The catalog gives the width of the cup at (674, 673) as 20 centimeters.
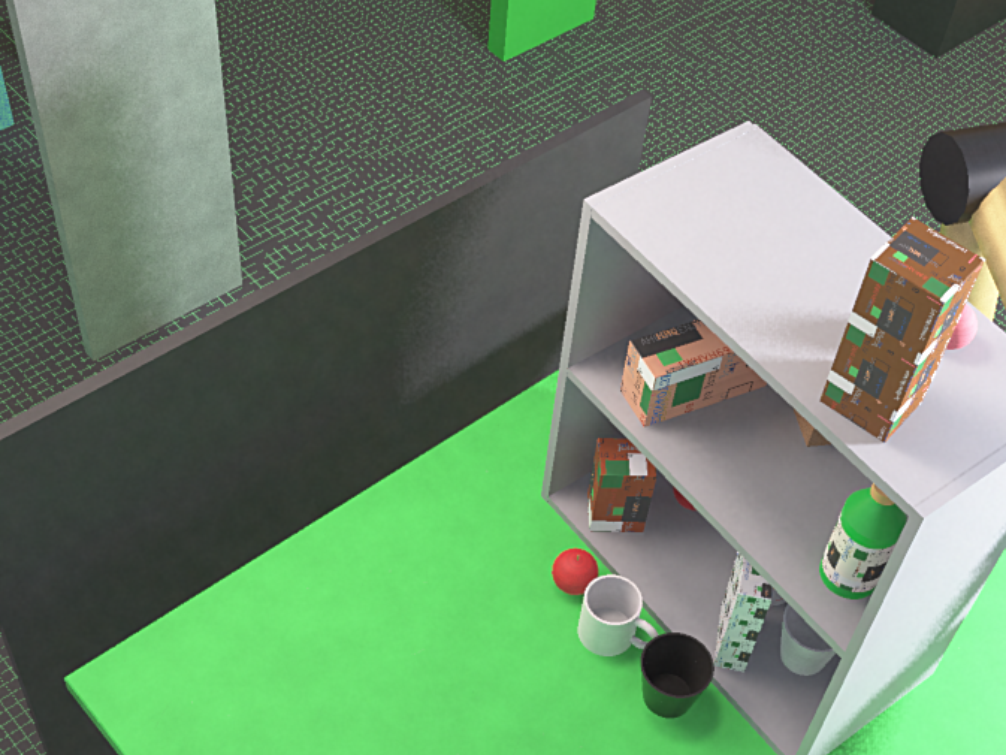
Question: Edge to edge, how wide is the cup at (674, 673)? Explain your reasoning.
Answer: Real span ≈ 20.0 cm (given)
So the width is 20.0 cm.
